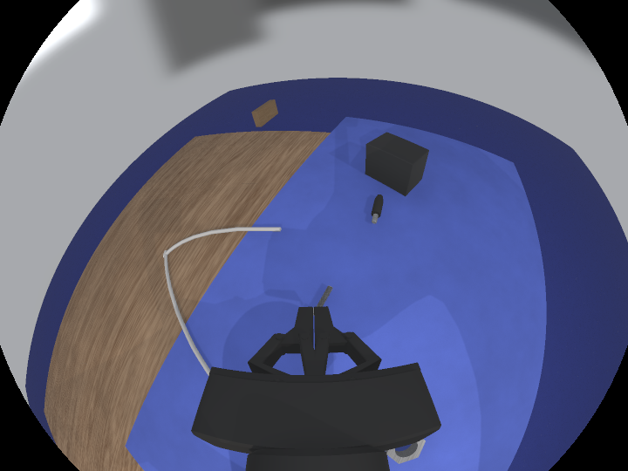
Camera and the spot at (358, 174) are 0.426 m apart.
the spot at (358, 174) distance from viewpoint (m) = 0.426
